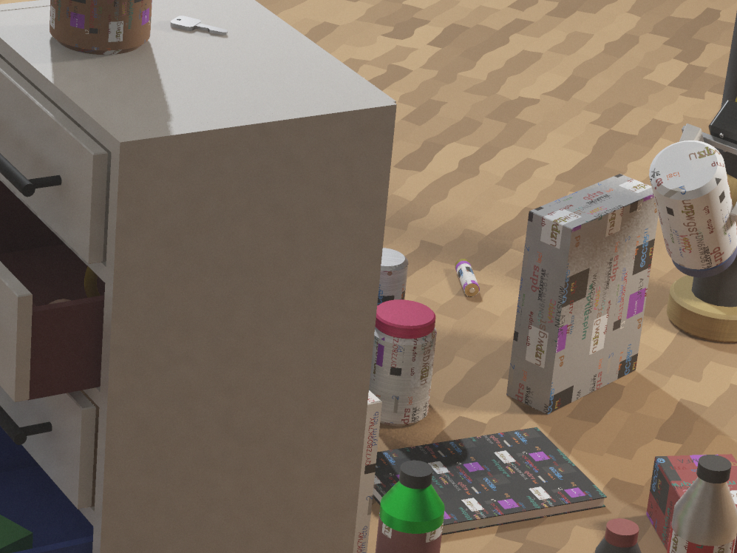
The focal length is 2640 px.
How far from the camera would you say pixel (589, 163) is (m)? 3.43 m
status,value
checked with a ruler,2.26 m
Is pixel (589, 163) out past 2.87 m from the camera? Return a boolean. false
